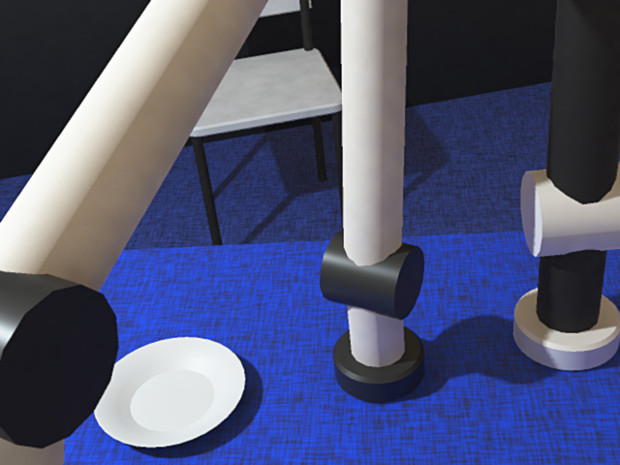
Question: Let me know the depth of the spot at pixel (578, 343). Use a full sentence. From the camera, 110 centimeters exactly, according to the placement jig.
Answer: The depth of the spot at pixel (578, 343) is 110 centimeters.

